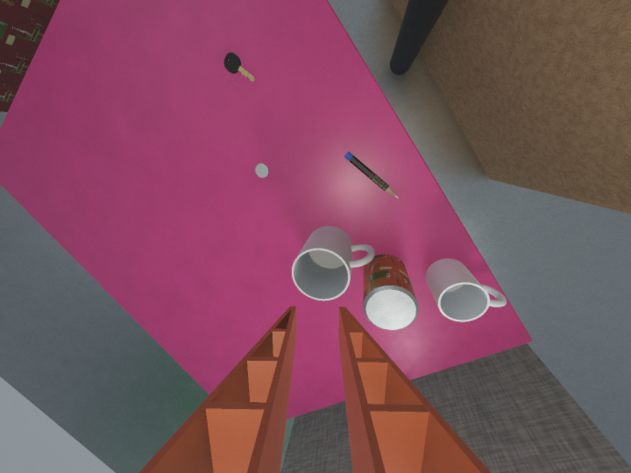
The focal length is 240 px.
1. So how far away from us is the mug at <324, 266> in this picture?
44 centimetres
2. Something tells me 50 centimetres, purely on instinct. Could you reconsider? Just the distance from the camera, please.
44 centimetres
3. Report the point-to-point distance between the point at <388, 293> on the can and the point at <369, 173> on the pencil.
18 centimetres
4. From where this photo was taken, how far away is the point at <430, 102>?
103.4 centimetres
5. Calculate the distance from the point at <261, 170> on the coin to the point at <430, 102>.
99.4 centimetres
